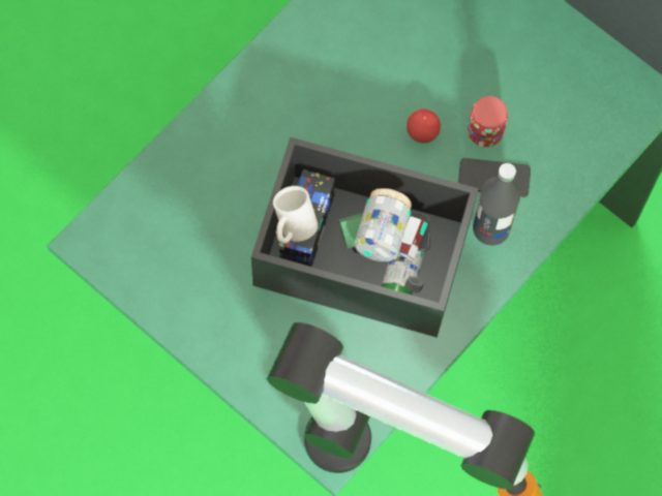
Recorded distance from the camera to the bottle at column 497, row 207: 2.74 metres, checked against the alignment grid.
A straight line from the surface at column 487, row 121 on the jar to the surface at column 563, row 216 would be 0.19 metres long.
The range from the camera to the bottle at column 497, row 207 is 2.74 metres.
